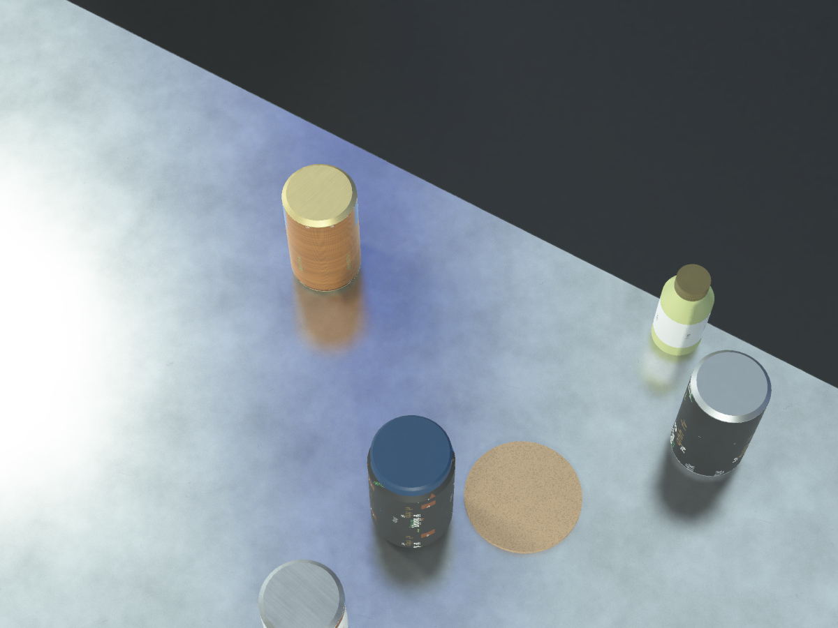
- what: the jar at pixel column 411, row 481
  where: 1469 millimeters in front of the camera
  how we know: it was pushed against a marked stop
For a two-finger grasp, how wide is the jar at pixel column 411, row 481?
83 millimeters
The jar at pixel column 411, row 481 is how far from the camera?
1469 millimeters
